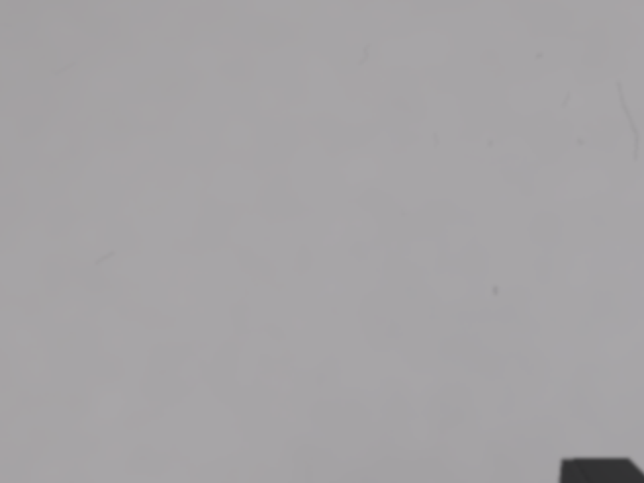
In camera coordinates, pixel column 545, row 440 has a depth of 21.9 centimetres.
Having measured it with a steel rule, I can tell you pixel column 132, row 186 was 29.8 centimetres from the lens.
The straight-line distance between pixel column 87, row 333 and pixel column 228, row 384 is 5.1 centimetres.
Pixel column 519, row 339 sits 24 centimetres from the camera.
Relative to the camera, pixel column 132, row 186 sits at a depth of 29.8 centimetres.
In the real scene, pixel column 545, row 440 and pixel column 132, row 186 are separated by 16.7 centimetres, point to point.
